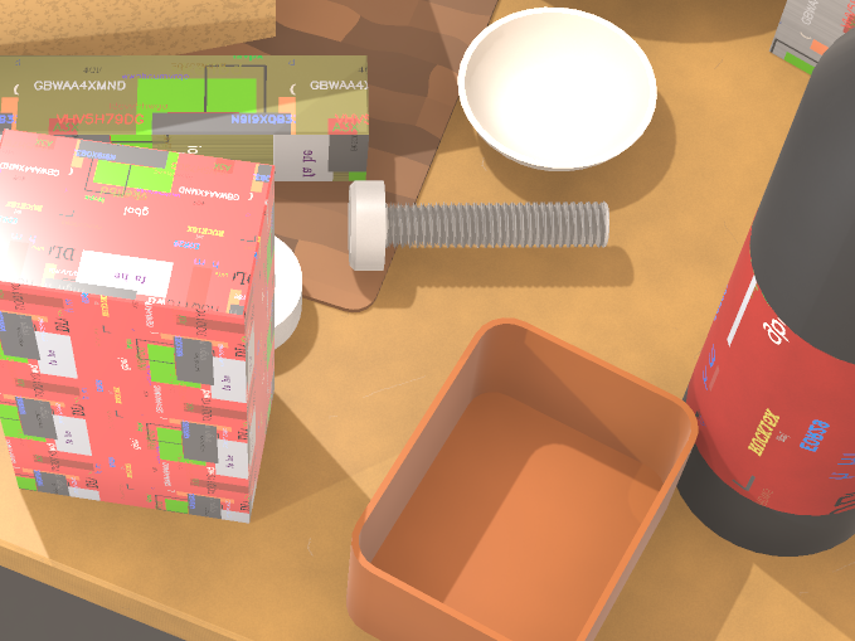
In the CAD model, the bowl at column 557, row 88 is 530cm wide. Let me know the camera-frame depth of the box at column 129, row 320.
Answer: about 66.7cm
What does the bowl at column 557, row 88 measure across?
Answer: Roughly 8.6cm. The 530cm figure must have the wrong number or unit.
